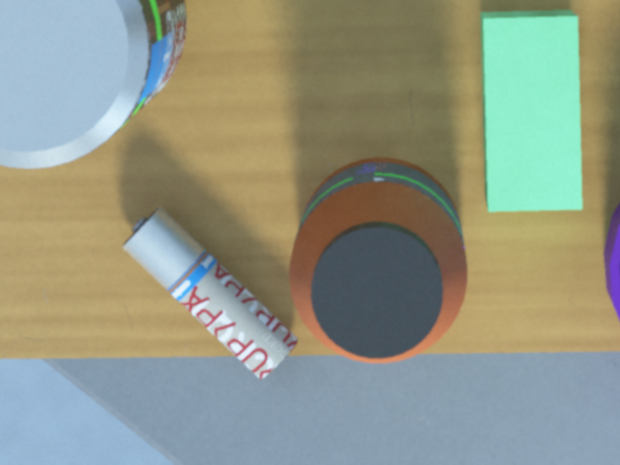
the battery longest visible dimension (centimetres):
5.1
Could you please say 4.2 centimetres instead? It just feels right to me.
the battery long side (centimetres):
5.1
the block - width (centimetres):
2.4
